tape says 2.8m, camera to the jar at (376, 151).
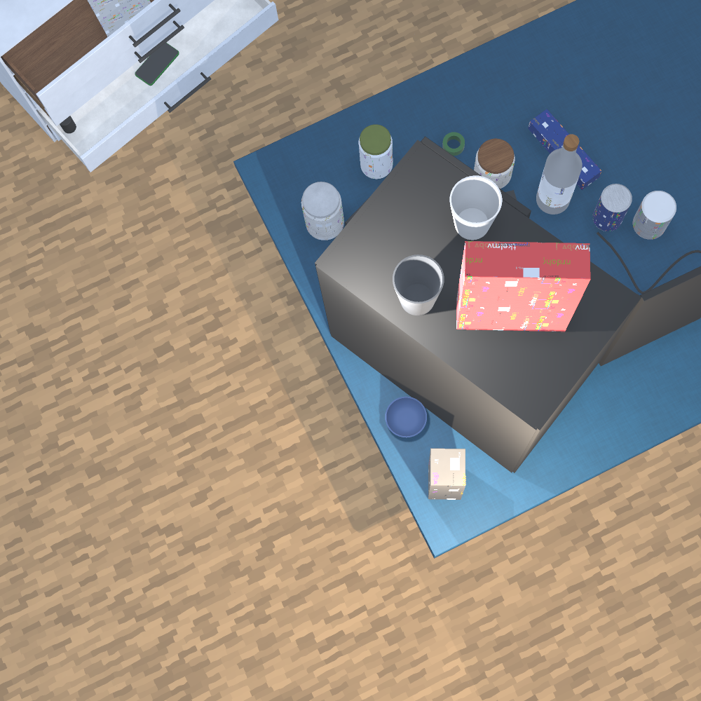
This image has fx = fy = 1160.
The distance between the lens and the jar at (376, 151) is 2.8m.
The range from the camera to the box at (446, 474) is 2.52m.
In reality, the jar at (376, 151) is 0.08m wide.
